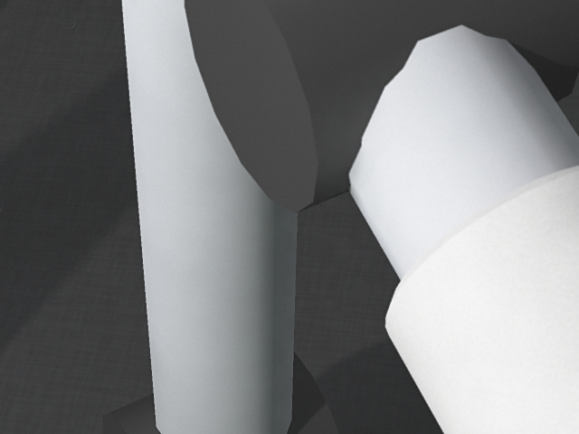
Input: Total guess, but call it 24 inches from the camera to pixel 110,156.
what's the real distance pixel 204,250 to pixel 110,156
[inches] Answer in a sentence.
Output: It's about 17.8 inches.
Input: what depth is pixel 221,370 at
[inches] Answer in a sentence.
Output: It's roughly 24.8 inches from the lens.
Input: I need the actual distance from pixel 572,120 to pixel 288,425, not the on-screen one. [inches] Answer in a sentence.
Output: I'd say 15.6 inches.
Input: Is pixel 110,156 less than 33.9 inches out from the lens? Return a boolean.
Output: False
